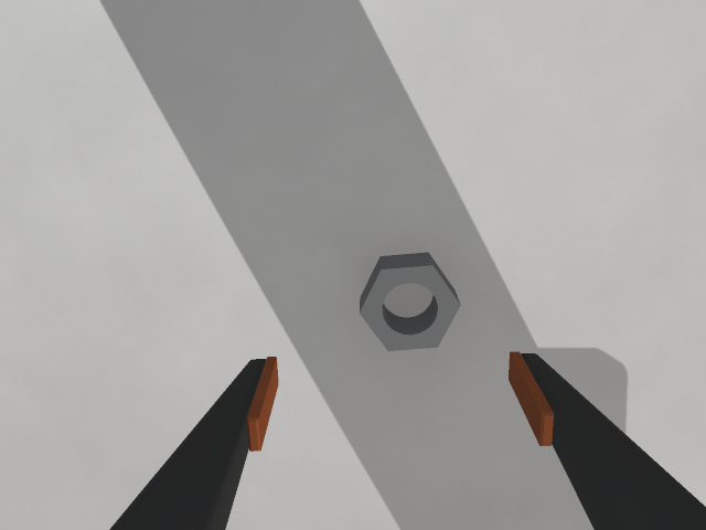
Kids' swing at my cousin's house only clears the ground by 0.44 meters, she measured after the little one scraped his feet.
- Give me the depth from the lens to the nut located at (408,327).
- The depth is 0.282 meters.
